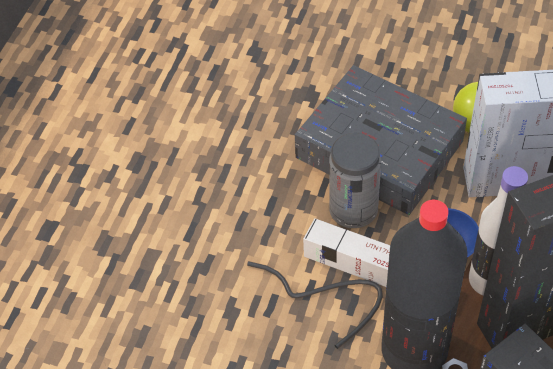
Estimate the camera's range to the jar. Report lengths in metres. 1.39
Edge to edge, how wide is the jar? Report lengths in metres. 0.07
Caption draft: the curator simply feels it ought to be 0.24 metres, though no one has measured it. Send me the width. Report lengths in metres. 0.07
